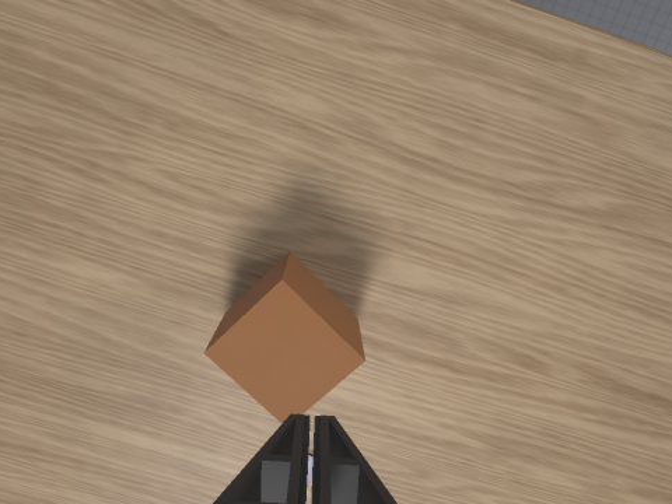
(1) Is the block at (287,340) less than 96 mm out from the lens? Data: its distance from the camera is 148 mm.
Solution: No.
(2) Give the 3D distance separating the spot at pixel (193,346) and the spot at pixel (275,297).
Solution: 59 mm.
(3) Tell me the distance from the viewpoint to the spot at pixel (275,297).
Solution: 144 mm.
